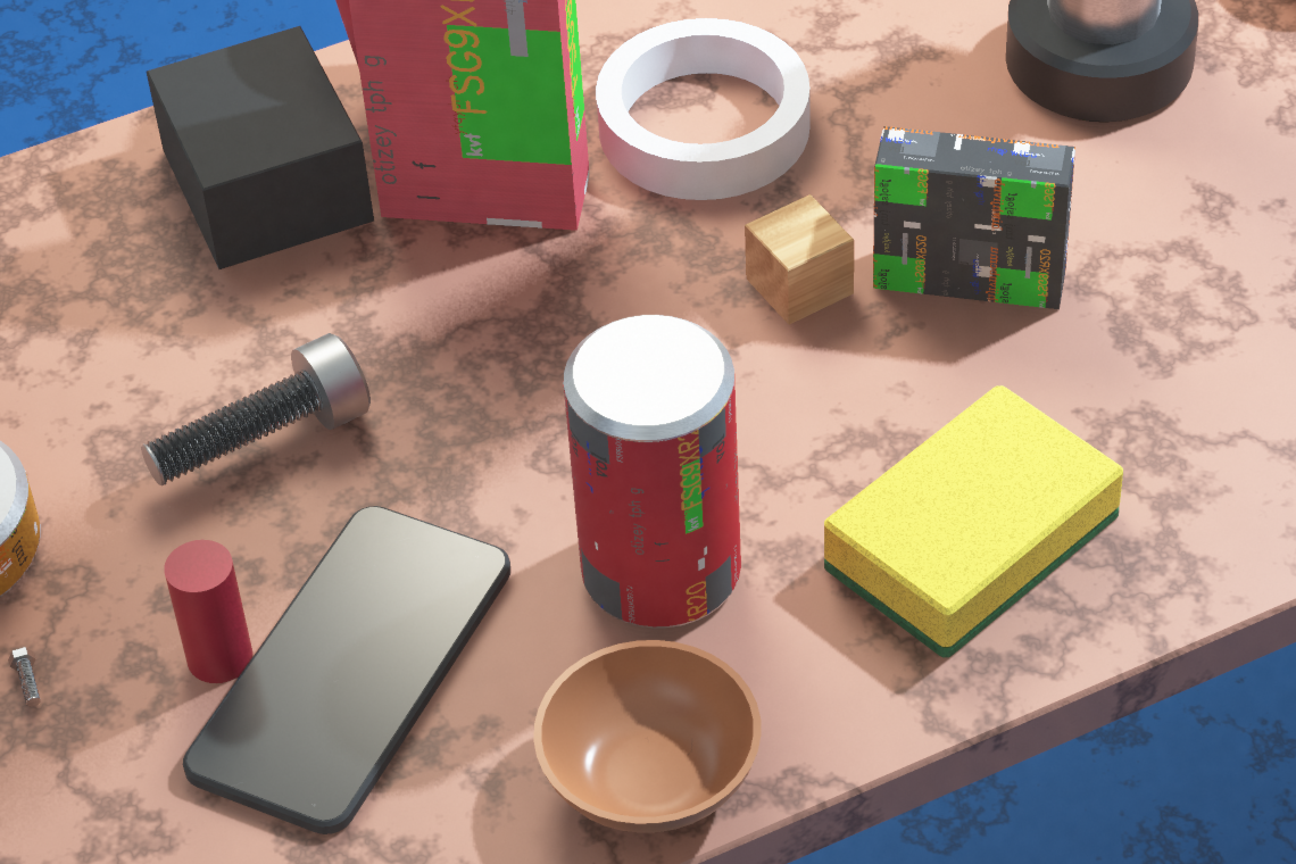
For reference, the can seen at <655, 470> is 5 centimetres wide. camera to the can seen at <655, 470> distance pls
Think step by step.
Physical span ≈ 5.0 cm (from the question)
Edge pixels: (572, 474), (737, 468)
Apparent span = √((737 - 572)² + (474 - 468)²) = 165 px
Focal length ≈ 3130 px
Depth = focal length · physical span / apparent span = 3130 · 5.0 / 165 = 94.8 cm
